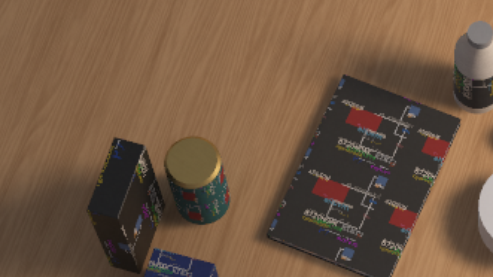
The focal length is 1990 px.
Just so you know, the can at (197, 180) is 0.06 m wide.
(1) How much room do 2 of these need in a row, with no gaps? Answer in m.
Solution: 0.12 m
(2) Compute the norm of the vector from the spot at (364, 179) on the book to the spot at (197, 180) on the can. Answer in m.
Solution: 0.22 m
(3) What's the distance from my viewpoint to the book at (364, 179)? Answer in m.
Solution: 2.34 m
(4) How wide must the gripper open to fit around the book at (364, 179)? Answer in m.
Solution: 0.15 m
